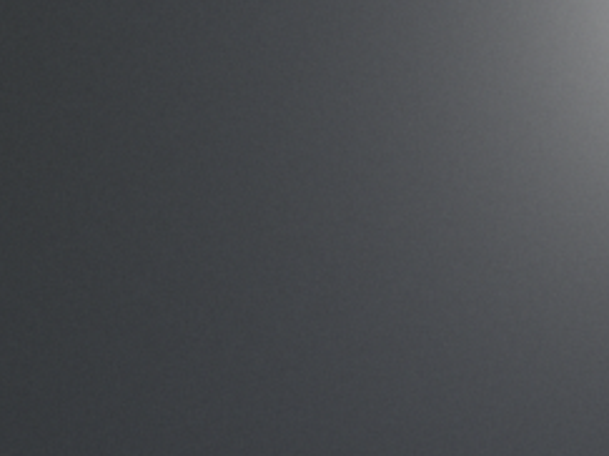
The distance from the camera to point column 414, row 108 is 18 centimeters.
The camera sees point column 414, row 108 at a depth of 18 centimeters.
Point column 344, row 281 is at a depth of 16.8 centimeters.
